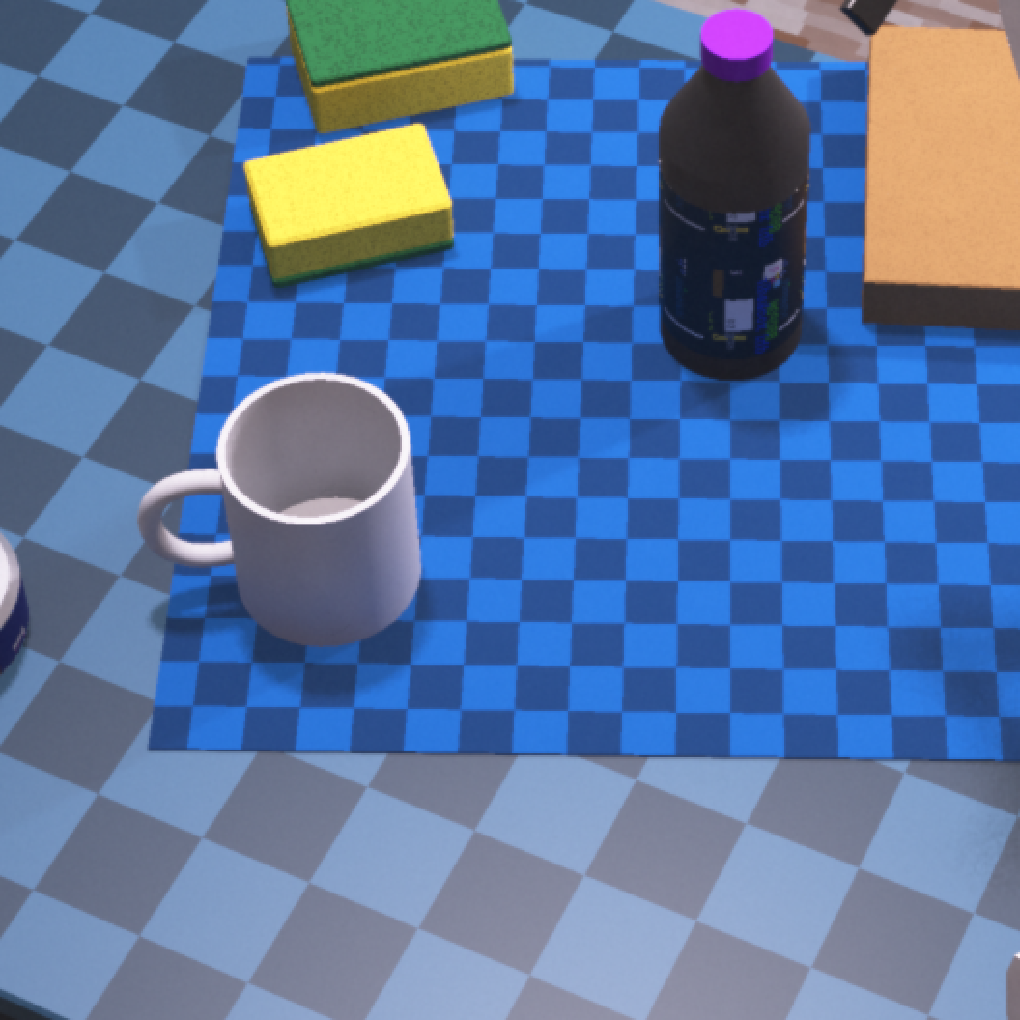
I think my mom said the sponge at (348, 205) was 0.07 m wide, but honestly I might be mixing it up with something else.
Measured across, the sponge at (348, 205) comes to 0.06 m.
